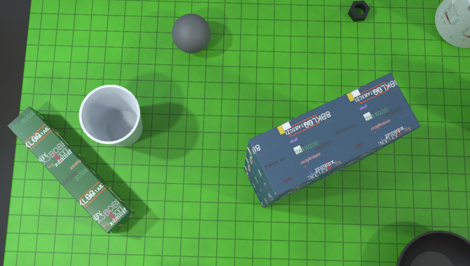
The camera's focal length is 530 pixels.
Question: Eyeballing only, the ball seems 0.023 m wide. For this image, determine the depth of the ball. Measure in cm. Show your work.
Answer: Real span ~ 5.1 cm
Edges: (172, 33), (210, 33)
Span in the image = 210 - 172 = 38 px
Distance = focal length * real span / span in the image = 530 * 5.1 / 38 = 71.1 cm
